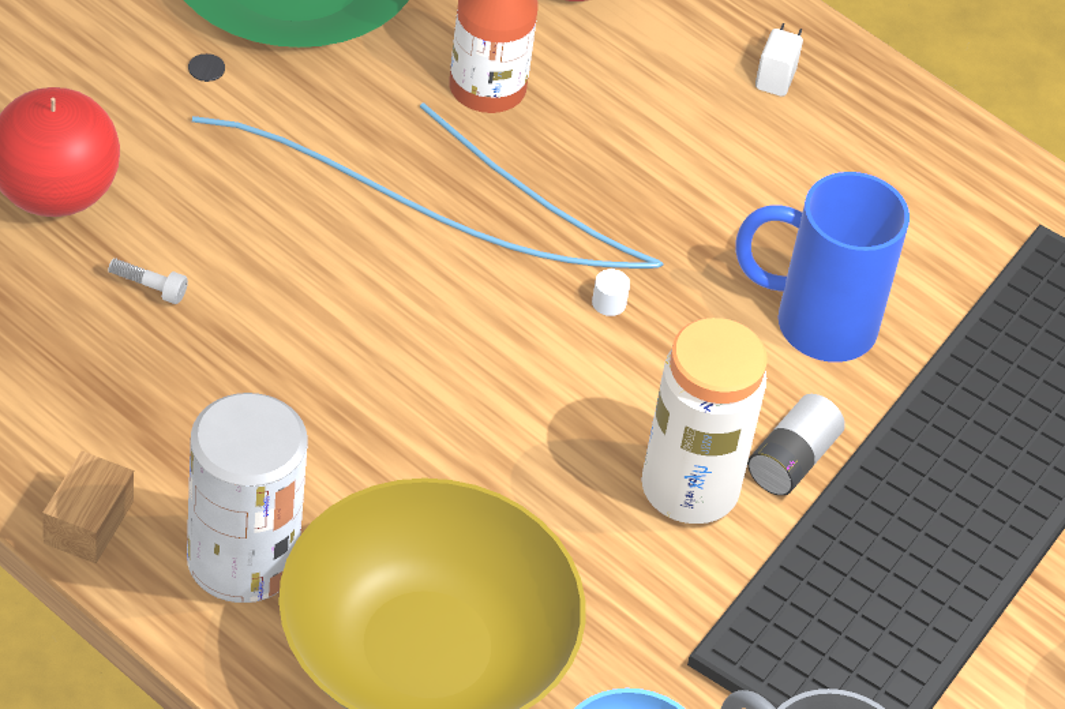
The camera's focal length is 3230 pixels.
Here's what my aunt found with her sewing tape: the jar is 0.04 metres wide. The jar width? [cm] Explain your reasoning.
True span ≈ 4.0 cm (your figure)
So the width is 4.0 cm.
